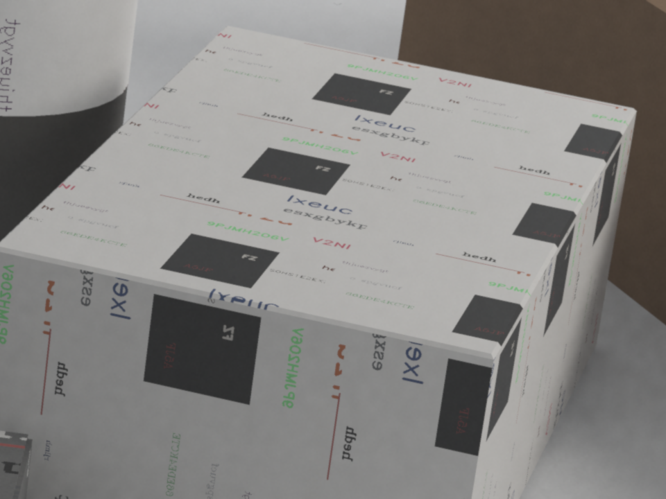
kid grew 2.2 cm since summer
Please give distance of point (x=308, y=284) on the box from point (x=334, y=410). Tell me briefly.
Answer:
Looks like 2.7 cm.
